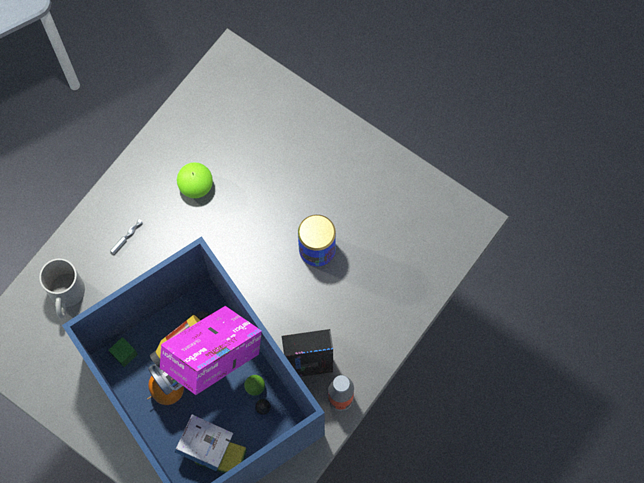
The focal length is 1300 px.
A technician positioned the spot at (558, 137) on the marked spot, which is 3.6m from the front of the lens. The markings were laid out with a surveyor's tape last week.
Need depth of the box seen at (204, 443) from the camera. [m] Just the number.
2.43
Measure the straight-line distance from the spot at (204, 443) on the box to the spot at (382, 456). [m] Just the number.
0.98
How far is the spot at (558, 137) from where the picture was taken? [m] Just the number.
3.6
